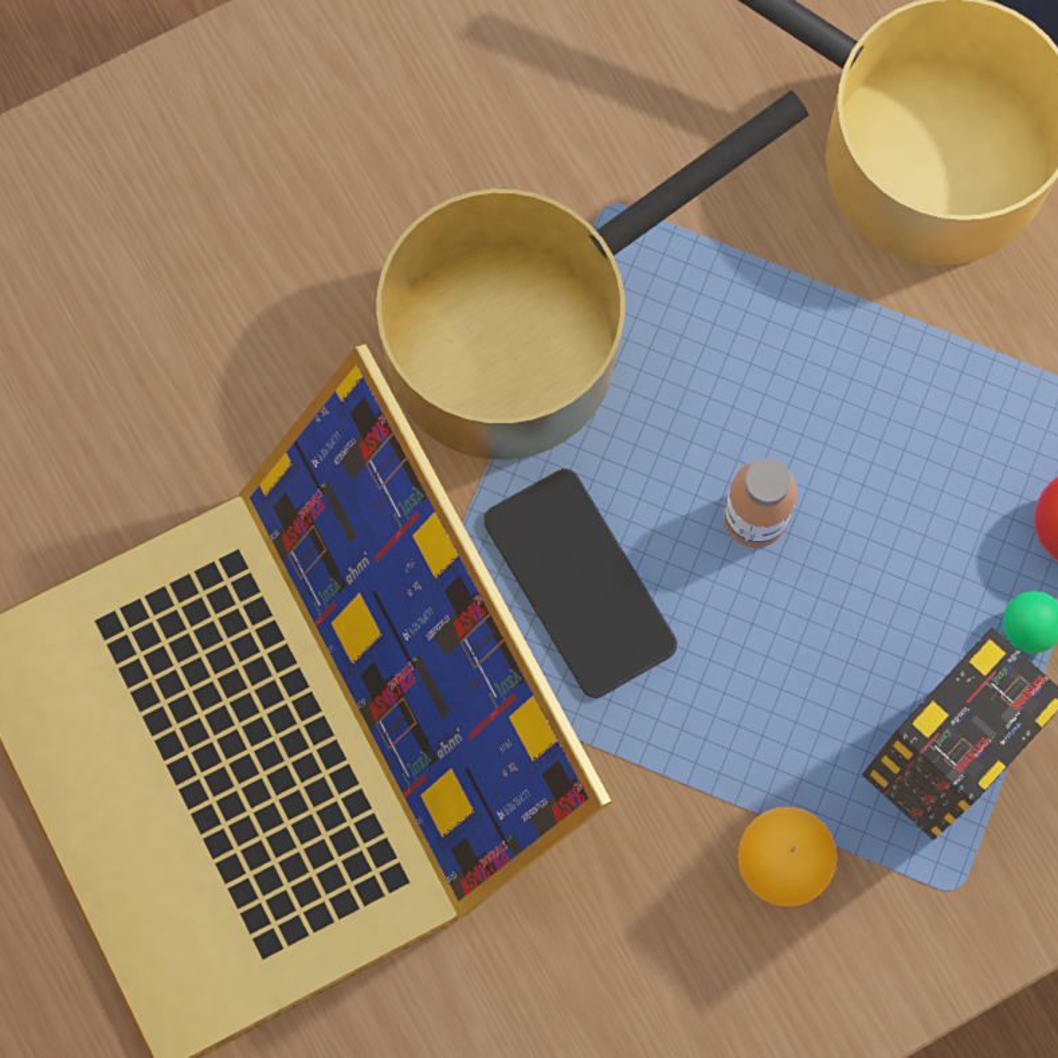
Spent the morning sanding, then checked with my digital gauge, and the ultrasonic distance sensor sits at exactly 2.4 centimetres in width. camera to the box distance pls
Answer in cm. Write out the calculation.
True span ≈ 6.5 cm
Edges: (925, 699), (1003, 770)
Apparent span = √((1003 − 925)² + (770 − 699)²) = 105 px
Focal length ≈ 2600 px
Distance = focal length × true span / apparent span = 2600 × 6.5 / 105 = 161.0 cm
